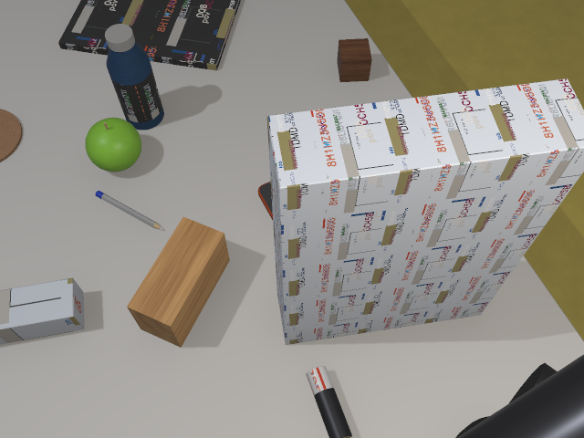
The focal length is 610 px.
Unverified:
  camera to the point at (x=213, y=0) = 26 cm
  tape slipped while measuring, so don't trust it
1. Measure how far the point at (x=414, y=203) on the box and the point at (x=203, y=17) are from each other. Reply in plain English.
~55.9 cm
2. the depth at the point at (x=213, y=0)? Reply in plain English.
Estimated at 87.5 cm.
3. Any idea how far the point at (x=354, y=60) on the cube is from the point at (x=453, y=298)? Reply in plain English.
That's roughly 34.5 cm.
